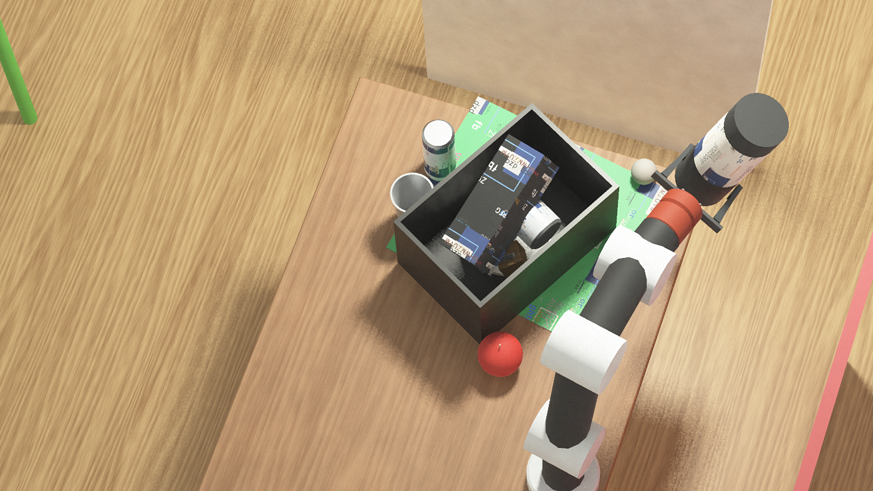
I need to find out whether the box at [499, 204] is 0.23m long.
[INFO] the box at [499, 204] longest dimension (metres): 0.2
